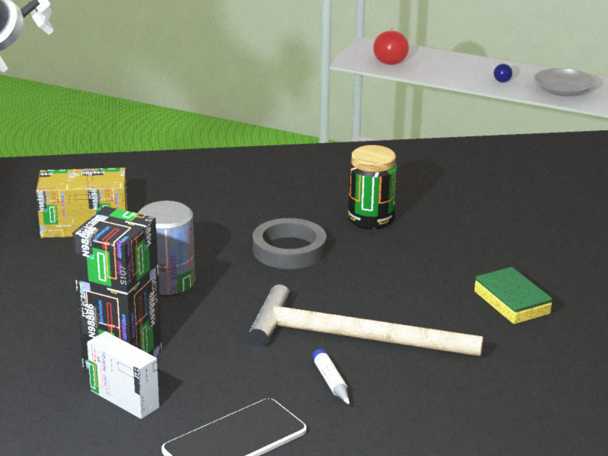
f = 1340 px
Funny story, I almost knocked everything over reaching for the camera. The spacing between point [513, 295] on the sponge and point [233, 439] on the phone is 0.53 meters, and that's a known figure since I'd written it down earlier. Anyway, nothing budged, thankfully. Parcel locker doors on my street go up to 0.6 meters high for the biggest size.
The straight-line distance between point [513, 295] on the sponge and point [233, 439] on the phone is 0.53 meters.
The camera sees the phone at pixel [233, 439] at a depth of 1.74 meters.
